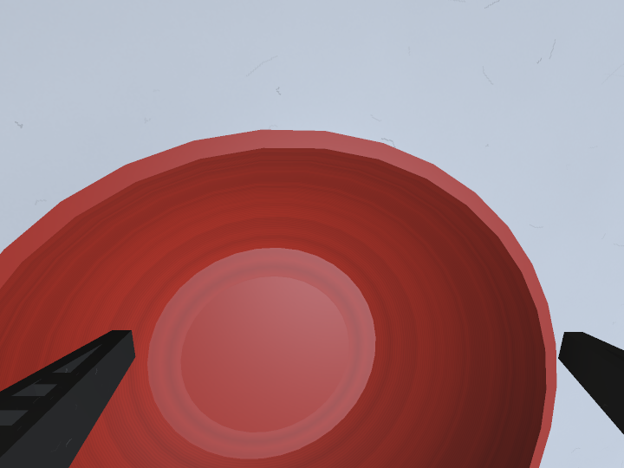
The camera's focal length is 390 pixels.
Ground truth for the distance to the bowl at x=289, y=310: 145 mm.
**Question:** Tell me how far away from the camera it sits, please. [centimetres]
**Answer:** 14.5 cm

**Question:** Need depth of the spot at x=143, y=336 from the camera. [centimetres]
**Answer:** 13.1 cm

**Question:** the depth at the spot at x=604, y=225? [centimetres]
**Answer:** 18 cm

